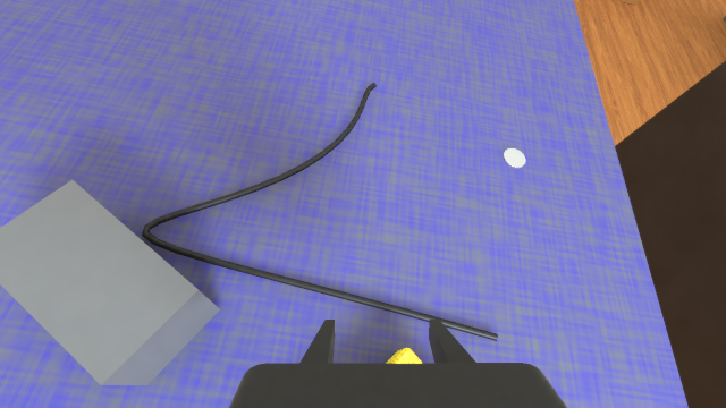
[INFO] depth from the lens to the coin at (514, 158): 332 millimeters
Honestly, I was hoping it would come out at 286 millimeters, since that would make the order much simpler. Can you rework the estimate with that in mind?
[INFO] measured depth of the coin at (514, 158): 332 millimeters
